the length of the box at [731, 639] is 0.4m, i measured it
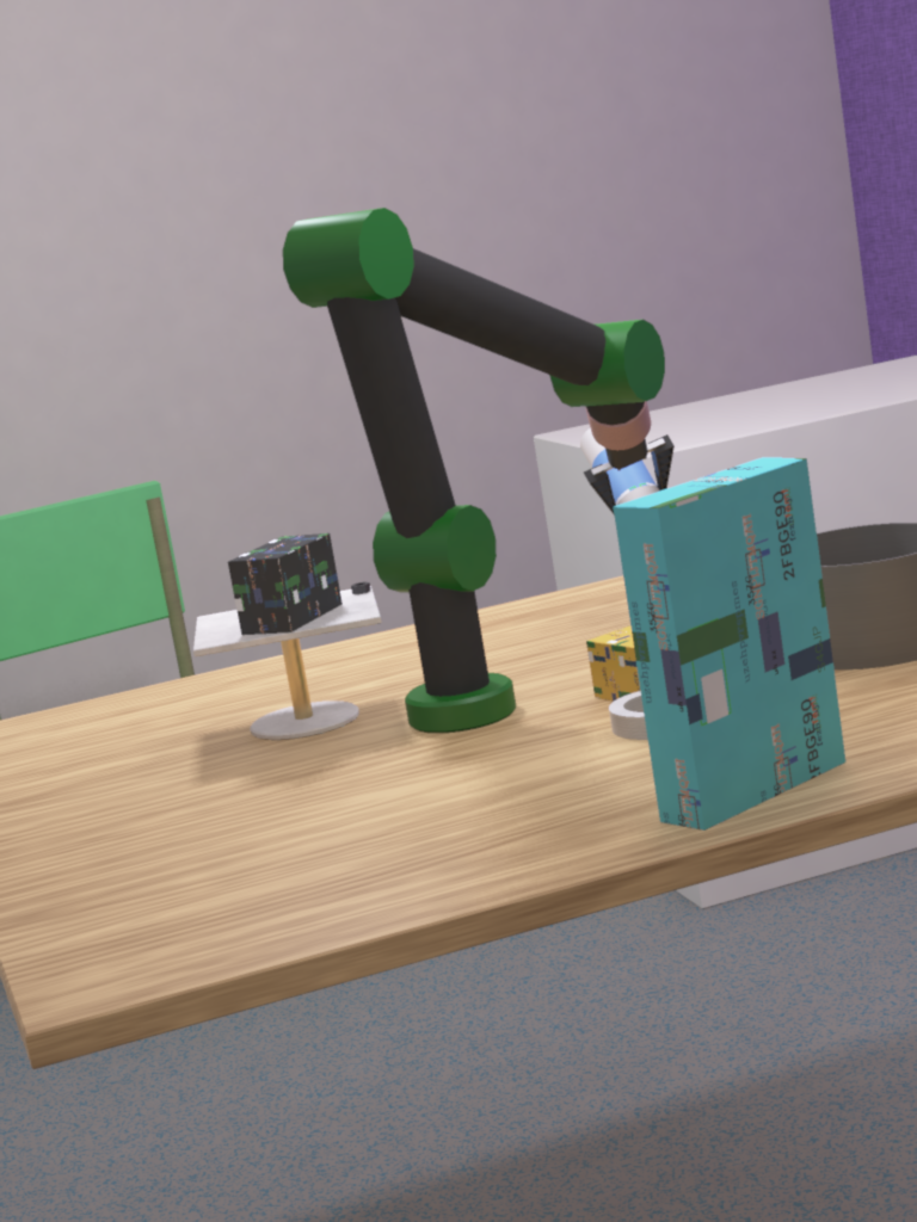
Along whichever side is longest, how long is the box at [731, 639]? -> 0.4m.
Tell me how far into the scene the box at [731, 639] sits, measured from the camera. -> 2.48m.
